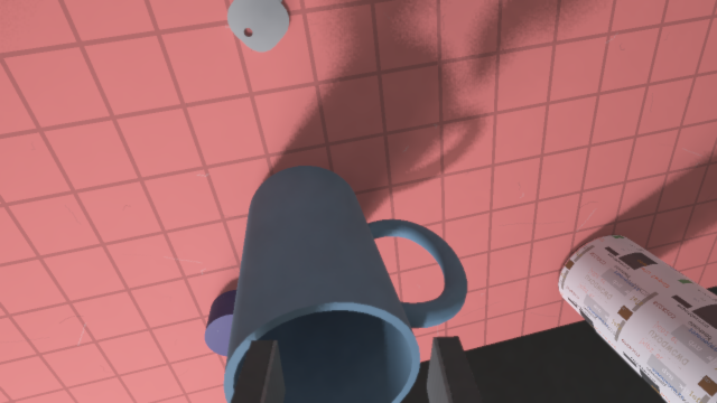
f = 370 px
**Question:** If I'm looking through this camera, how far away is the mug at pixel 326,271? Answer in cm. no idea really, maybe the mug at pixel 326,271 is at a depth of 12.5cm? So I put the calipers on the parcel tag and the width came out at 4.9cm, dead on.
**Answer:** 12.6

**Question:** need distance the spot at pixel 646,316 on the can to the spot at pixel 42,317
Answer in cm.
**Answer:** 36.3

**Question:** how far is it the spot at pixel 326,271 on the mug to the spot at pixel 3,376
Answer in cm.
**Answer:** 25.8

